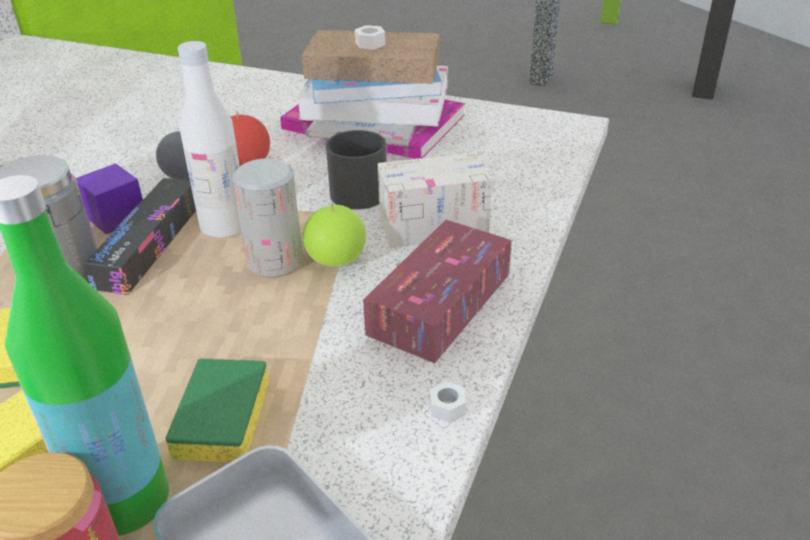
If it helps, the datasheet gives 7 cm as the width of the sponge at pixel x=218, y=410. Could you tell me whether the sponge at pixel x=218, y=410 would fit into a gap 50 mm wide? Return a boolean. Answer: False
